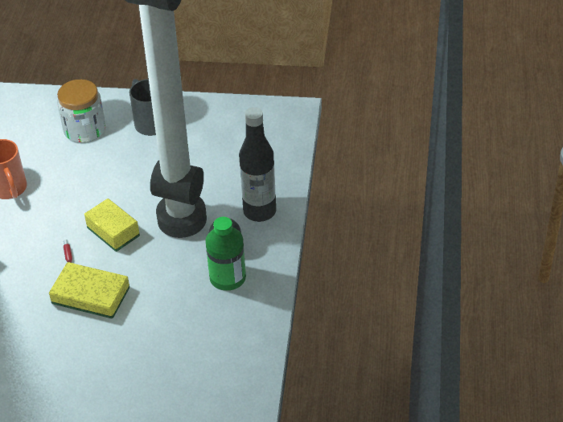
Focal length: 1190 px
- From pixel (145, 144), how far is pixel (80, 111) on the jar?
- 0.14 metres
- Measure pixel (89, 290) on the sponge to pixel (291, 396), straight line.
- 1.03 metres
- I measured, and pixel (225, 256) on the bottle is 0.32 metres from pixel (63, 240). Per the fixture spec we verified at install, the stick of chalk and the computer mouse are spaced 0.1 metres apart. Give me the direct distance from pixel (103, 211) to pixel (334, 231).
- 1.25 metres
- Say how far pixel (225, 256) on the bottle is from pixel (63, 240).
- 0.32 metres
